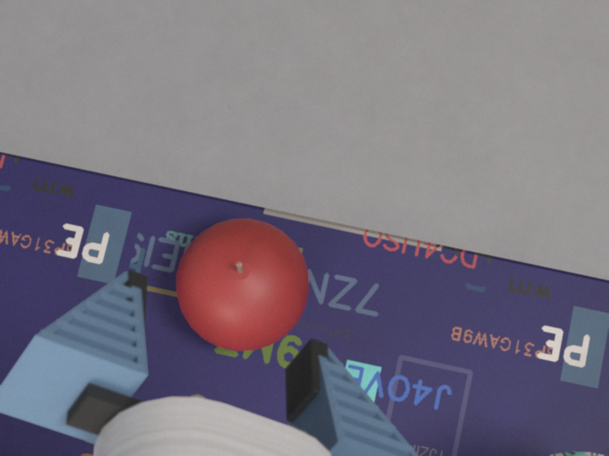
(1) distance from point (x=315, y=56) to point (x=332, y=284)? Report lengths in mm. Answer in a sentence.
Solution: The distance is about 1044 millimetres.
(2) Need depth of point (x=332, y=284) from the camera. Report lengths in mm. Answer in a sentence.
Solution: I'd say 792 millimetres.
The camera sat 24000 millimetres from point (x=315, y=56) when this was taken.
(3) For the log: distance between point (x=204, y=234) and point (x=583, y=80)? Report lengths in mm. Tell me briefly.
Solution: Around 1123 millimetres, point to point.
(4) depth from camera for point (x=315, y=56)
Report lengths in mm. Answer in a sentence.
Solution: 24000 millimetres can't be right. It looks like about 1813 millimetres.
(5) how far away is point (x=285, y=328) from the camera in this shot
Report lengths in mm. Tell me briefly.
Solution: 750 millimetres or so.
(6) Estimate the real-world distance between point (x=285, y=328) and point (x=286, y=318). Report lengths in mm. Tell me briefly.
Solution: Somewhere around 7 millimetres.
